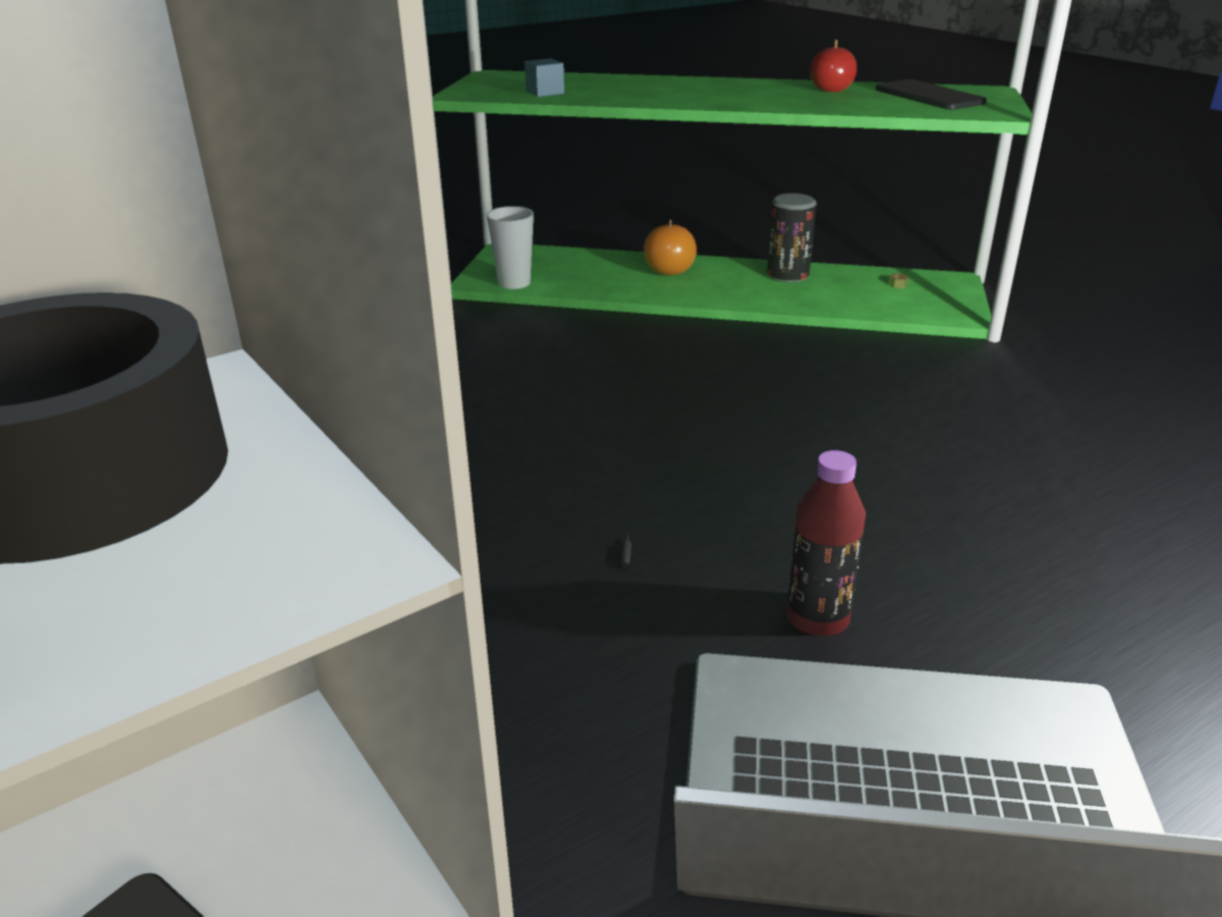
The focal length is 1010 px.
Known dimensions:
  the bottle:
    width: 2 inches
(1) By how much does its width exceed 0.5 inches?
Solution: 1.5 inches
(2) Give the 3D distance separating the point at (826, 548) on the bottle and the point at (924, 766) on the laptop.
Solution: 6.9 inches
